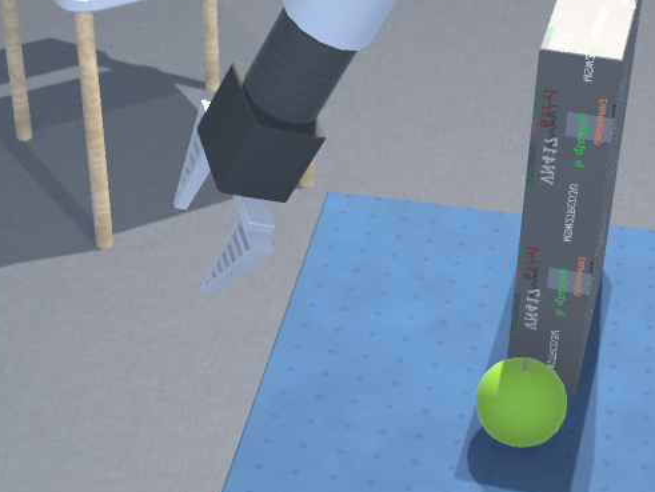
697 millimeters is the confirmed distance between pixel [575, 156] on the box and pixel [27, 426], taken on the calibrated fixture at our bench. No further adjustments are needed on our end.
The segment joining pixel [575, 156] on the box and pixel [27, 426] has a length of 697 millimeters.
